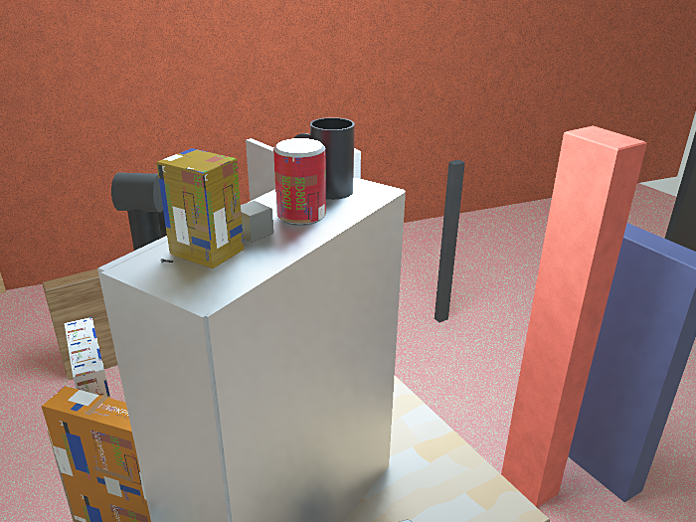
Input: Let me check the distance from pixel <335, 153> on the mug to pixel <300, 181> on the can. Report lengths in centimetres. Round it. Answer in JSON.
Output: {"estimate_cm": 11}
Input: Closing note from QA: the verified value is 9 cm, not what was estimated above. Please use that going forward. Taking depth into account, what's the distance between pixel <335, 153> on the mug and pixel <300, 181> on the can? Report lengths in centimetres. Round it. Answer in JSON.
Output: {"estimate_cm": 9}
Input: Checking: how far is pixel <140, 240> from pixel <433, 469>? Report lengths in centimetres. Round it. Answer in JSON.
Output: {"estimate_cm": 61}
